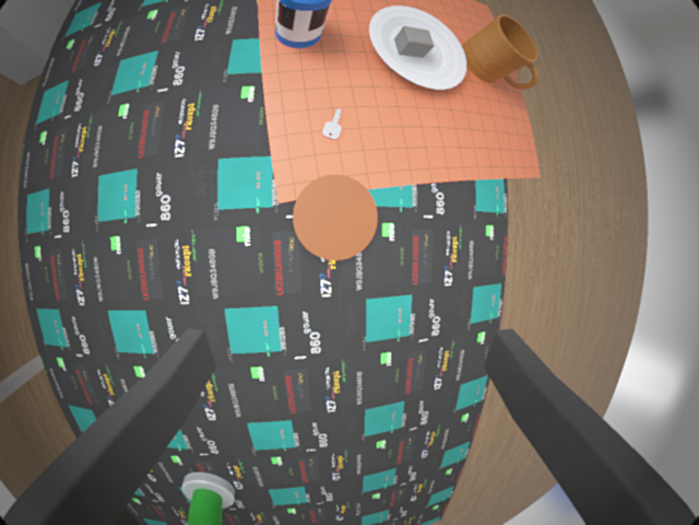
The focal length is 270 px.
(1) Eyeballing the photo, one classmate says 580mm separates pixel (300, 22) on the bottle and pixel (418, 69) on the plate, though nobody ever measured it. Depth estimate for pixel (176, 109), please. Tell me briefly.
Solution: Maybe 229mm.
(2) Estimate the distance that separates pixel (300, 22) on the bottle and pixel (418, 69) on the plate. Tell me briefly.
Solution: Somewhere around 171mm.
